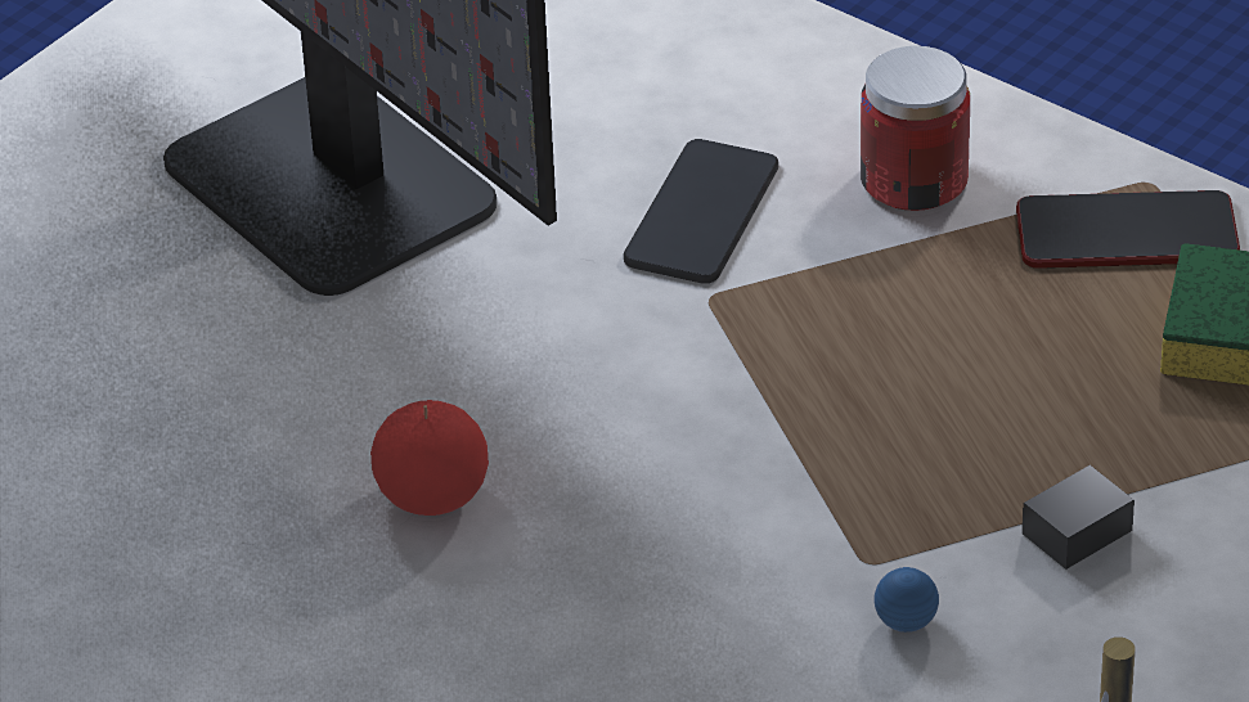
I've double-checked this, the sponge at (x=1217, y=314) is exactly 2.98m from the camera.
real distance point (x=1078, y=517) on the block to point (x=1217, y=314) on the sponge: 0.22m
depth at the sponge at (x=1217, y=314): 2.98m
